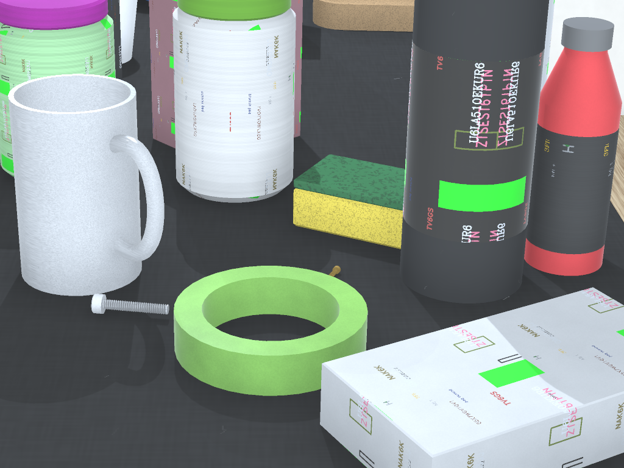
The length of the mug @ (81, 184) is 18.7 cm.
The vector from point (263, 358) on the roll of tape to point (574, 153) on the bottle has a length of 33.9 cm.
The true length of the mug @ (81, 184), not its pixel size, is 18.7 cm.
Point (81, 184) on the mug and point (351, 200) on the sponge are 26.2 cm apart.
